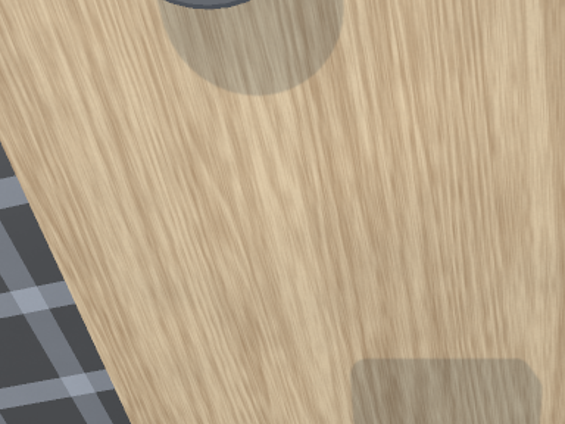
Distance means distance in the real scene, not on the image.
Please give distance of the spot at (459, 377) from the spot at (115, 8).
Estimated: 14.3cm.
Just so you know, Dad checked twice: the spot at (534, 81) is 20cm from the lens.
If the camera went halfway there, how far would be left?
That would be 10cm.
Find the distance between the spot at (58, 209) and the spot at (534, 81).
I get 13.8cm.
